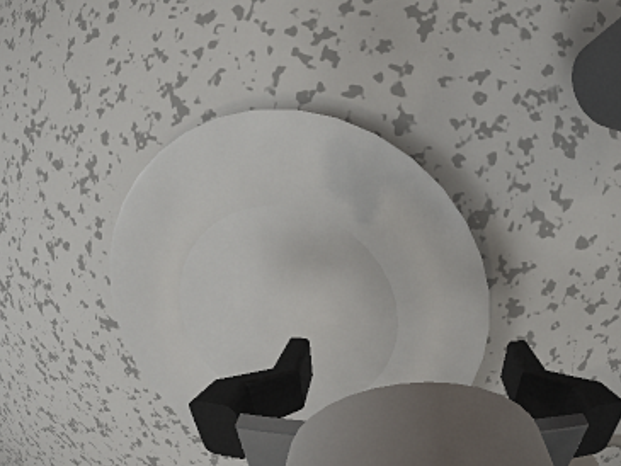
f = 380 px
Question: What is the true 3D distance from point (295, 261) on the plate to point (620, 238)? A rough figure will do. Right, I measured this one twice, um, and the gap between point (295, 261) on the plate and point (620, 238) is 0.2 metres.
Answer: That's given as 0.2 metres.

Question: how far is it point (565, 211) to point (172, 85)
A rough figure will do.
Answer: Straight line: 0.24 metres.

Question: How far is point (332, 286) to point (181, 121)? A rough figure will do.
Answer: Straight line: 0.13 metres.

